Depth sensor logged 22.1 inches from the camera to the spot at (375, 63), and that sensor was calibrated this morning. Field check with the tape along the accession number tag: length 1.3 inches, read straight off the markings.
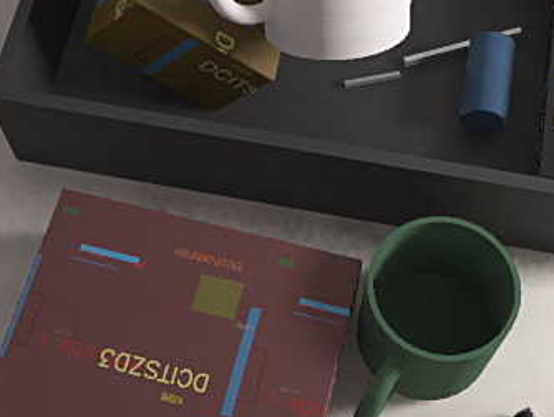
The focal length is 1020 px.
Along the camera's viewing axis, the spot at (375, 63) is 22.1 inches out.
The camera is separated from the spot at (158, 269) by 17.9 inches.
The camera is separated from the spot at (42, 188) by 21 inches.
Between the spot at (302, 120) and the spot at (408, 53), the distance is 2.8 inches.
